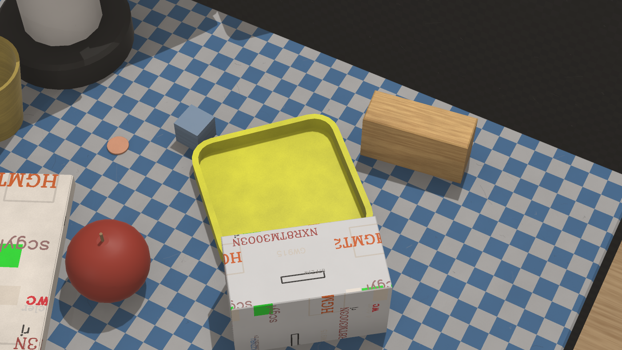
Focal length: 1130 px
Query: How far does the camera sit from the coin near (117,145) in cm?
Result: 102.9
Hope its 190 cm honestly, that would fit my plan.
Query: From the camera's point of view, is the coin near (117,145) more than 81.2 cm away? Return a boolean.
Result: true
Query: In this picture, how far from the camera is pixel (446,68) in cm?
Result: 141
